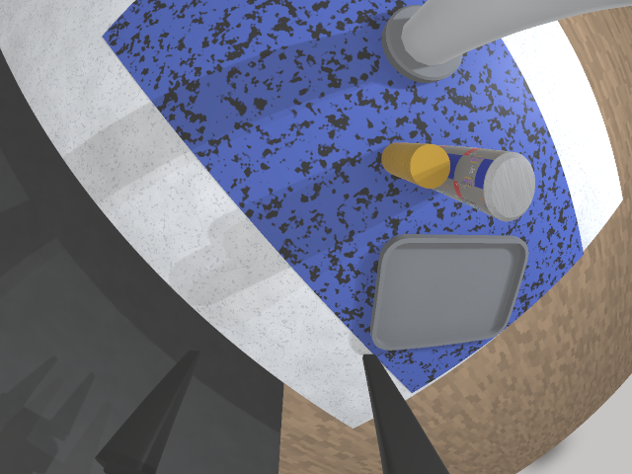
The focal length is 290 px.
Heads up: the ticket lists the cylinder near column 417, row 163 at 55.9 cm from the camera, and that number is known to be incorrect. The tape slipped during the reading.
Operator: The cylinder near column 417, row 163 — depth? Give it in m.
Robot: Around 0.214 meters.
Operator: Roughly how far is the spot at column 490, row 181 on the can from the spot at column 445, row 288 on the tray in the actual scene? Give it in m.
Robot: Around 0.21 meters.
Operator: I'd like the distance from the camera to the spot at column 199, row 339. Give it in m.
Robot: Around 0.587 meters.
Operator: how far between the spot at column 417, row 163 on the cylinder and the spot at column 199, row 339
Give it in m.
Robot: Around 0.578 meters.
